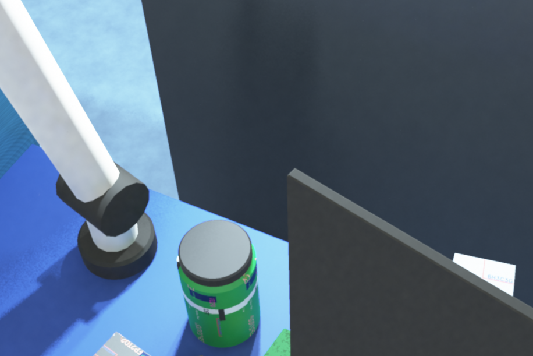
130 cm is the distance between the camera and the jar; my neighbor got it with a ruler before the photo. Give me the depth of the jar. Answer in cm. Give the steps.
Depth = 130.0 cm (from the question)
No estimate is needed, so the answer is 130.0 cm.
